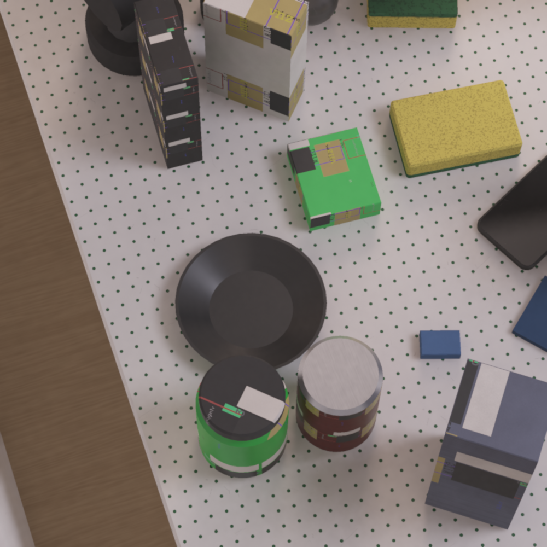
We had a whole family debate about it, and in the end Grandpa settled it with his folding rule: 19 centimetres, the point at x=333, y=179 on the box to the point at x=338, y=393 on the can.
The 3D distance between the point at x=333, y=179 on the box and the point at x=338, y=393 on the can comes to 19 centimetres.
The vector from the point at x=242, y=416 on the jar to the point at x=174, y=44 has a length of 25 centimetres.
